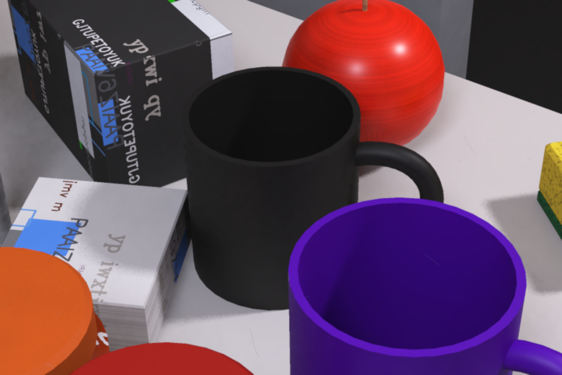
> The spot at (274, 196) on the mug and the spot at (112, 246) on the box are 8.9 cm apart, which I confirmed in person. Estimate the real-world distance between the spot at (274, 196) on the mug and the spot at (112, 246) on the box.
8.9 cm
